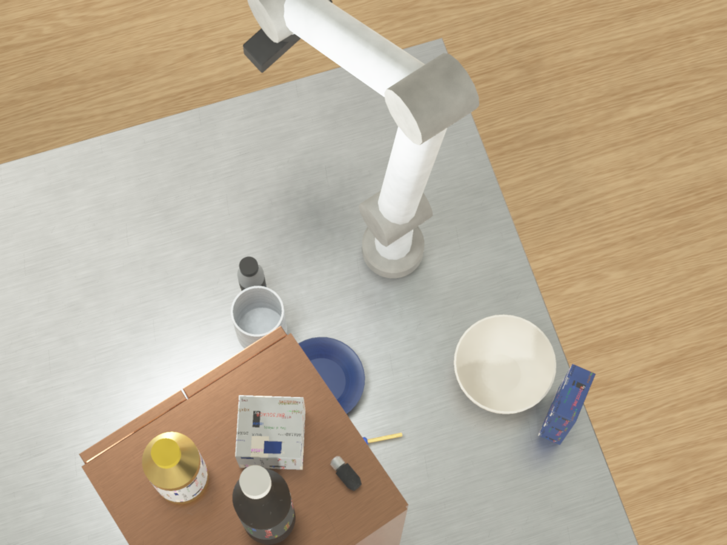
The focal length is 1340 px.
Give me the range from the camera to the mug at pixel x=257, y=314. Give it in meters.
2.23 m
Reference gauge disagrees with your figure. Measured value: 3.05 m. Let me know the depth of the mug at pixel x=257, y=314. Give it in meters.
3.05 m
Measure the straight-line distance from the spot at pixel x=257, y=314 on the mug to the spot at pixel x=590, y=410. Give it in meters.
1.59 m
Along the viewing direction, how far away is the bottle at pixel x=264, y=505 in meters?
1.85 m
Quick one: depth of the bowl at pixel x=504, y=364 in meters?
3.01 m
